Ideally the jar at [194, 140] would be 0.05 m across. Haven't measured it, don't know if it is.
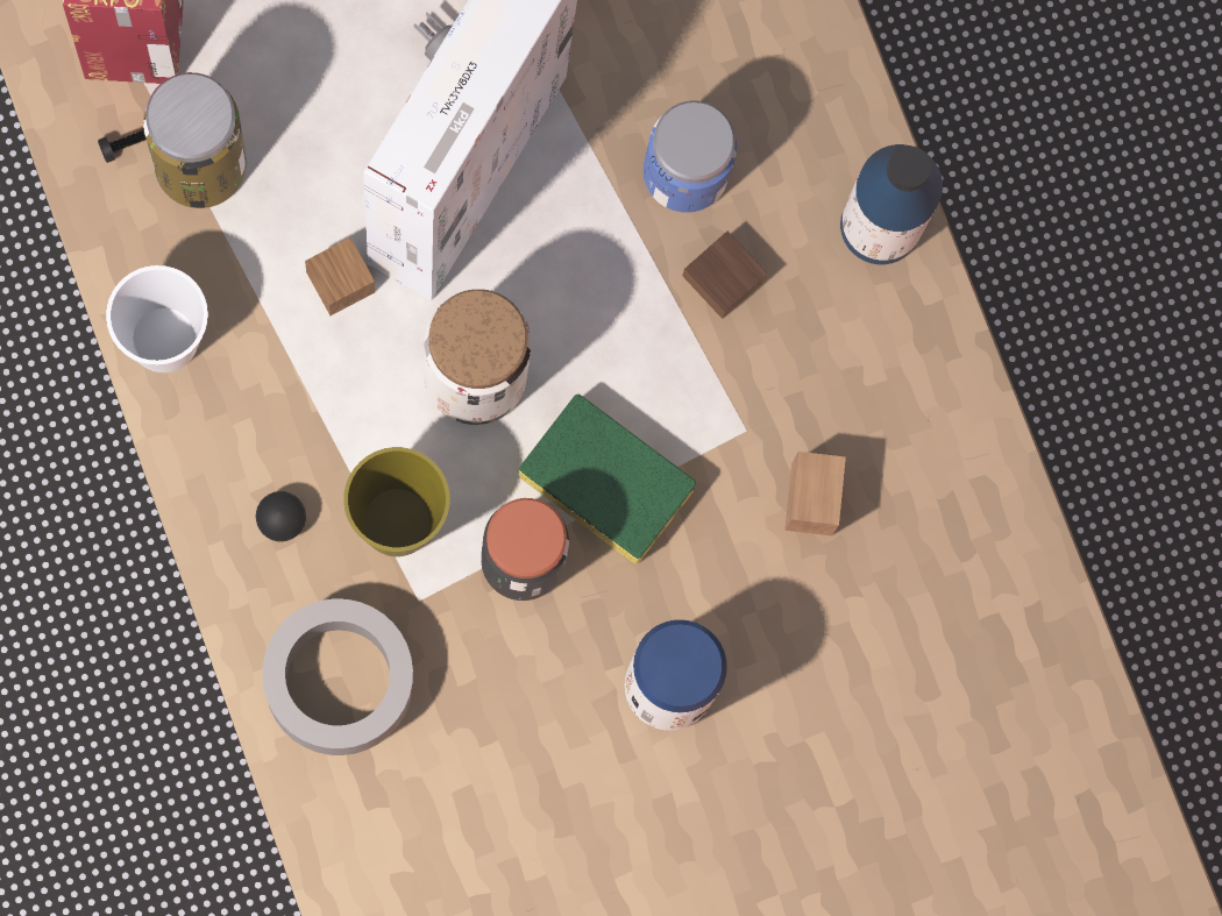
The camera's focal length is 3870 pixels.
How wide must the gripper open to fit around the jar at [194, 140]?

0.07 m

